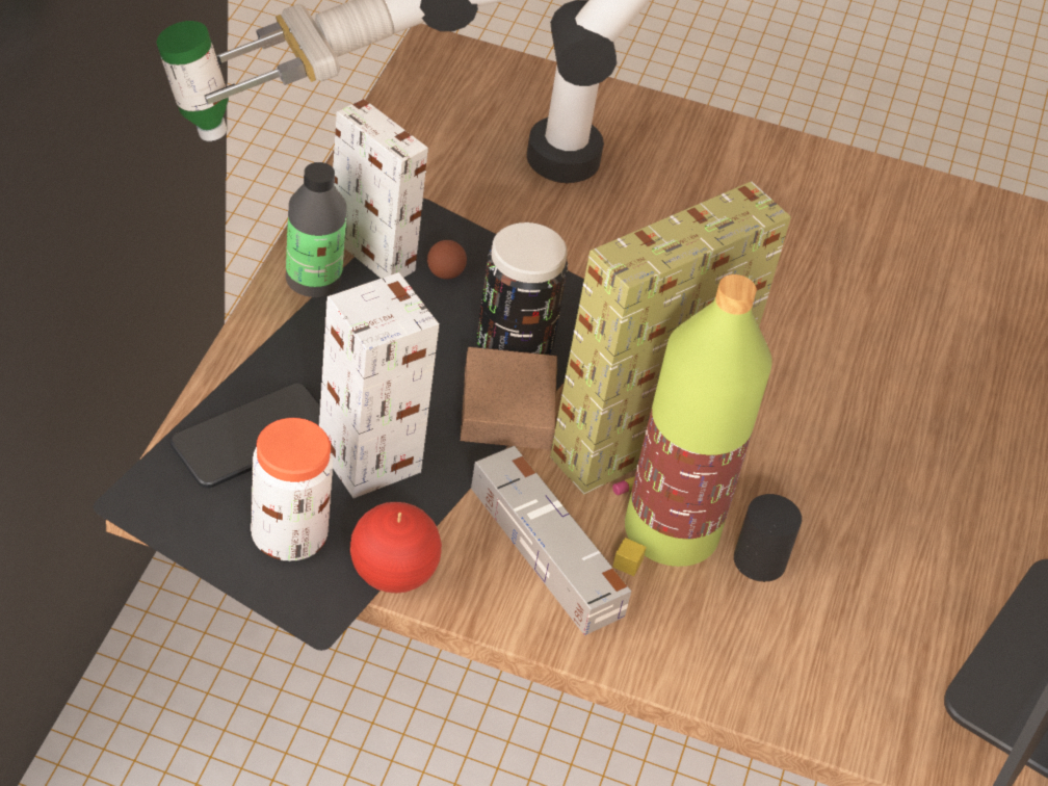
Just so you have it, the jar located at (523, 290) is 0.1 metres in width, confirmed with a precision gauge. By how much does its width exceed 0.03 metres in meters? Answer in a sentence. It works out to 0.07 metres.
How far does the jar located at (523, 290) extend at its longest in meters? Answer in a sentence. It's 0.17 metres long.
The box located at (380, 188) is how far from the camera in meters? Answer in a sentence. It's 2.61 metres away.
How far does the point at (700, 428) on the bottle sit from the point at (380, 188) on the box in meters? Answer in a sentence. I get 0.6 metres.
